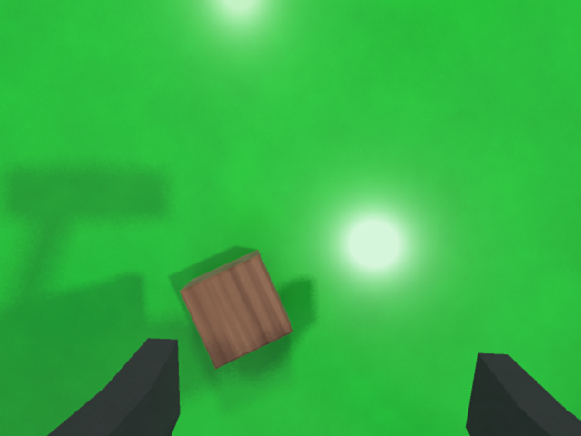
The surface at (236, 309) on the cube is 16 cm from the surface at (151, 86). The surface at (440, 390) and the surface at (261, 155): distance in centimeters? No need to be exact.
21 cm
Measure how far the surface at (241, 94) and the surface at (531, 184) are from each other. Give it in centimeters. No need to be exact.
I get 22 cm.
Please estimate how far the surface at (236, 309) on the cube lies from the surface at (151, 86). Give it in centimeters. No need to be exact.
It's 16 cm.
